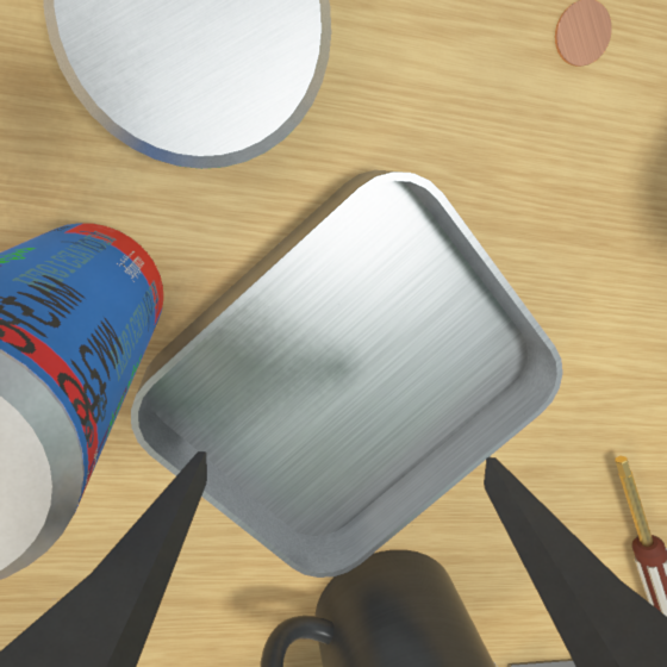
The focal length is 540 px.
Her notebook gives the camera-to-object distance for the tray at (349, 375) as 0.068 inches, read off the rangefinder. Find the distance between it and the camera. 0.068 inches can't be right. It looks like about 9.5 inches.
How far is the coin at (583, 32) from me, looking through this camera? The depth is 8.4 inches.
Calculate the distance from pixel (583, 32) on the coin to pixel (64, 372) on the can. roughly 8.9 inches
